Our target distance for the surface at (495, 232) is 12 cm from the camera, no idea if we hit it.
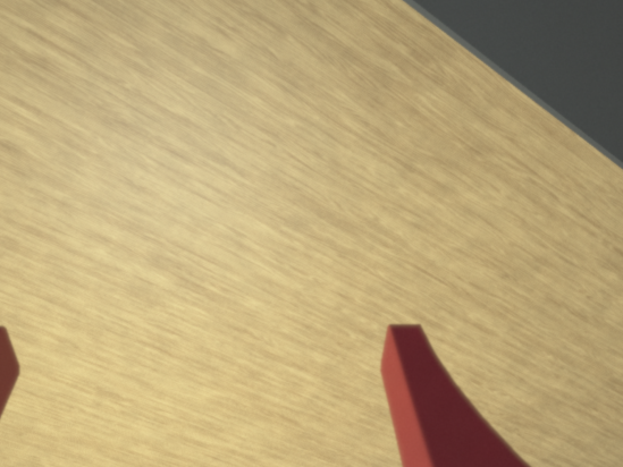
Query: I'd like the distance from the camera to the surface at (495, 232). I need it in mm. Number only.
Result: 1298
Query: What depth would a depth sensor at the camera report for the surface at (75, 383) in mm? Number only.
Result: 1473
